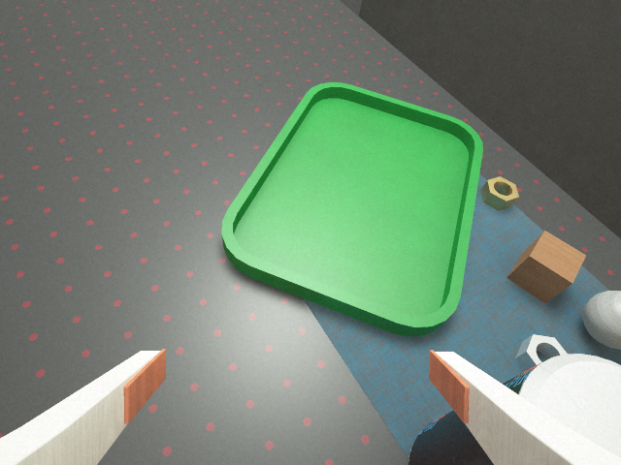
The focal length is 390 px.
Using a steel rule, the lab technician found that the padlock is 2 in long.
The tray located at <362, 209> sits 12.8 in from the camera.
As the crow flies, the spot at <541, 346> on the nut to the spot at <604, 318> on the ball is 1.7 in.
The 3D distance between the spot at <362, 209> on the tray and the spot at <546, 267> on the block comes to 5.5 in.
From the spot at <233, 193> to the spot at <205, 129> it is 3.3 in.
